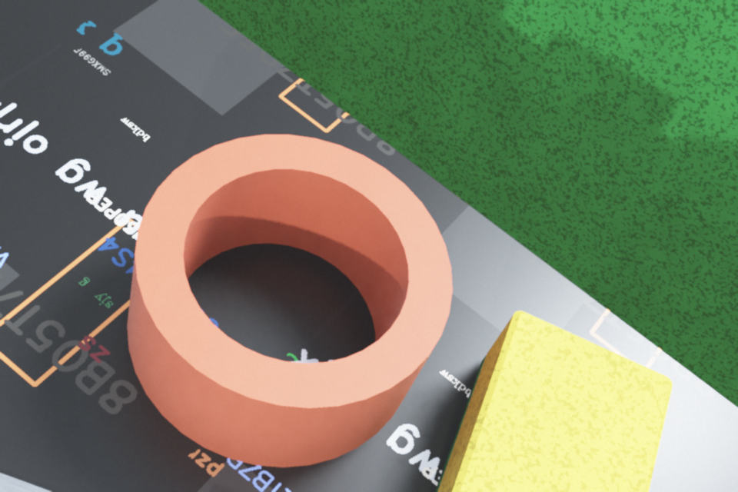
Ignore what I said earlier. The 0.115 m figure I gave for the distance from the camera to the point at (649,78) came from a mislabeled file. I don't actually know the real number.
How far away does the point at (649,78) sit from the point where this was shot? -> 0.646 m
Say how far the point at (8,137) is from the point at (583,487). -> 0.249 m
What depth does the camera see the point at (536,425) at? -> 0.367 m
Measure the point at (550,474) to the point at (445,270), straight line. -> 0.077 m
